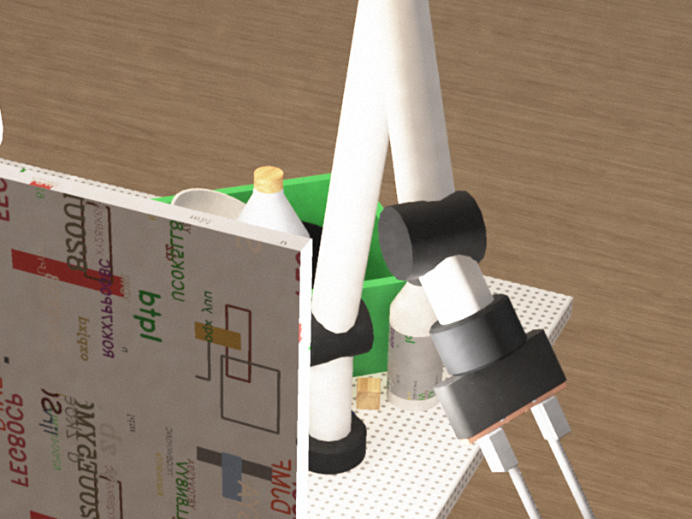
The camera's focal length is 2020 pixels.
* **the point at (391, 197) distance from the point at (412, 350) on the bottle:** 2.12 metres
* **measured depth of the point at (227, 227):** 1.55 metres
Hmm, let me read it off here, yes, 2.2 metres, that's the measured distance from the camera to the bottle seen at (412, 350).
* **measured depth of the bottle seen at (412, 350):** 2.2 metres
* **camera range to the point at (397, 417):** 2.23 metres
